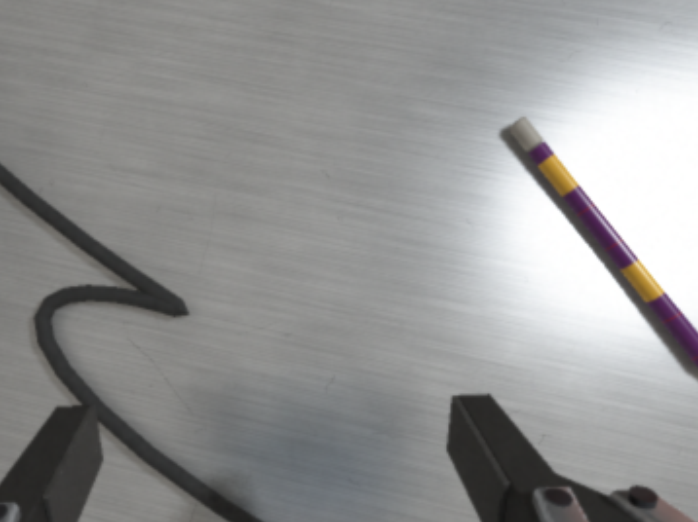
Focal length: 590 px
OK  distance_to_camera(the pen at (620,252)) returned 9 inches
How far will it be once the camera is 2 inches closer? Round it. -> 7 inches
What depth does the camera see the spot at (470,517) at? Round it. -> approximately 9 inches
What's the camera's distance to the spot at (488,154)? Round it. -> approximately 9 inches
